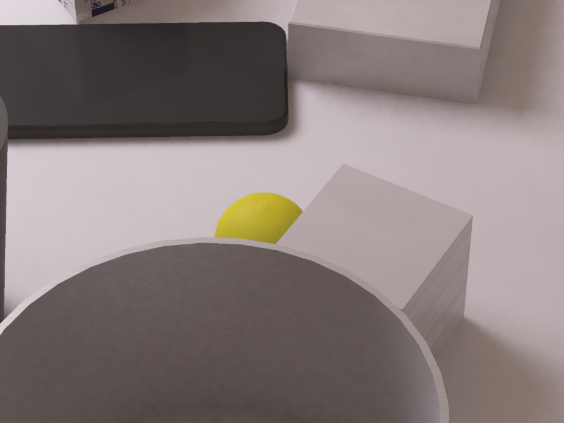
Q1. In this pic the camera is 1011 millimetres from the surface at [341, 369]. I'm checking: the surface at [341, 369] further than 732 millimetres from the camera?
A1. yes

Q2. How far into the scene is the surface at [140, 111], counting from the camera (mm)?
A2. around 1229 millimetres

